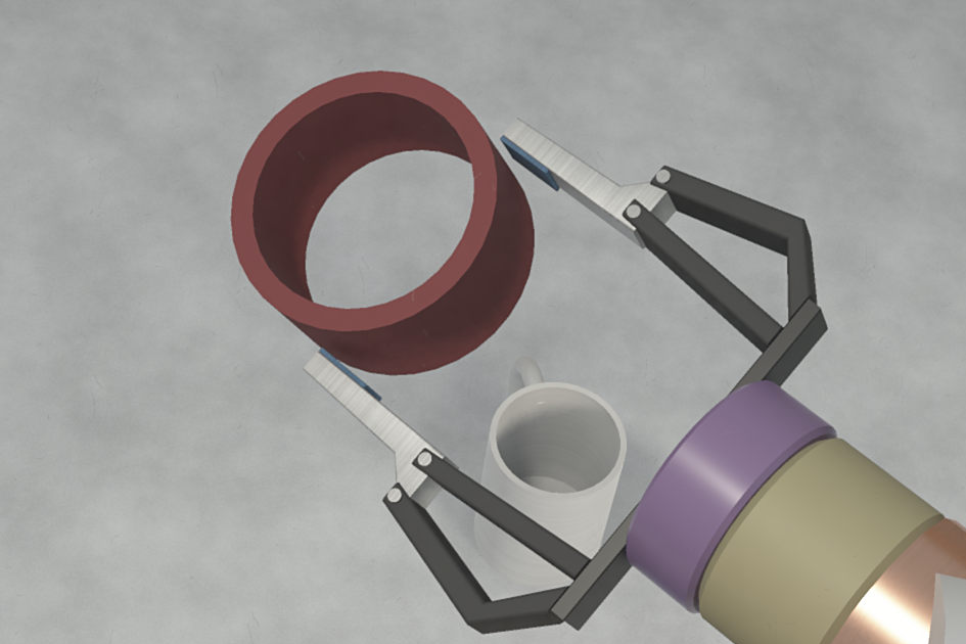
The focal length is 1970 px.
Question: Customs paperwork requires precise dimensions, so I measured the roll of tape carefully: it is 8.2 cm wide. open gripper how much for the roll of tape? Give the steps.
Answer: True size ~ 8.2 cm, as given
There's nothing to calculate: the width is 8.2 cm.
